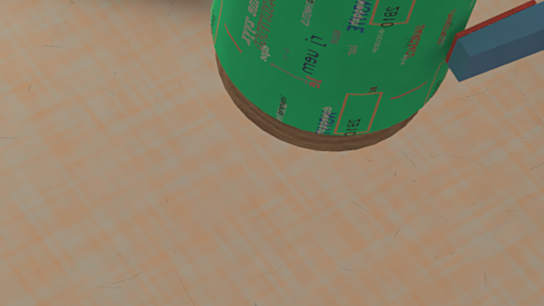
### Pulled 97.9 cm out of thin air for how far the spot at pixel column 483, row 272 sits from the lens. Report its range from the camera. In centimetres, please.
76.1

